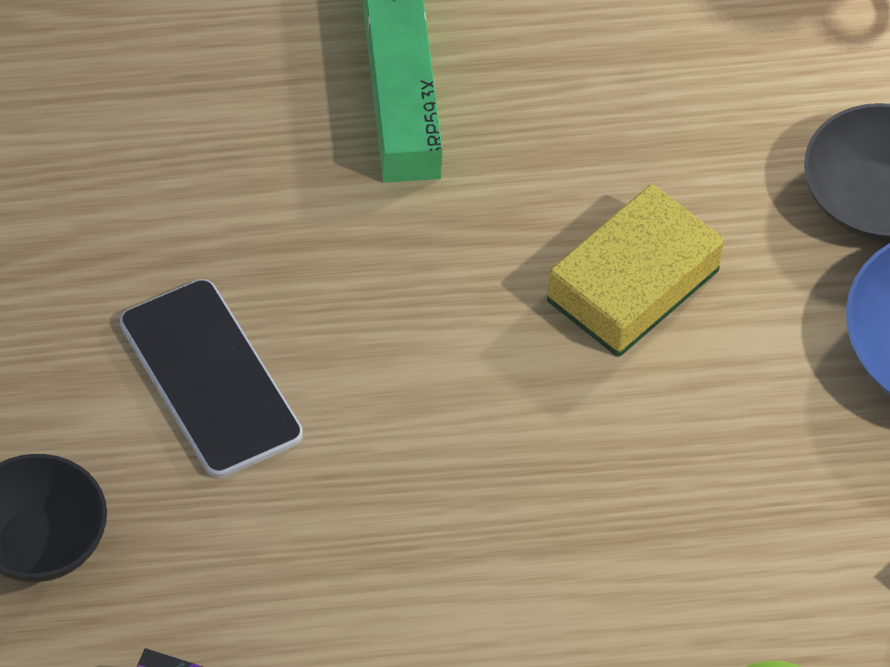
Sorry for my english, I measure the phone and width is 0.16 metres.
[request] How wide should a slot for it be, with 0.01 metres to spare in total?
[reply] 0.17 metres.
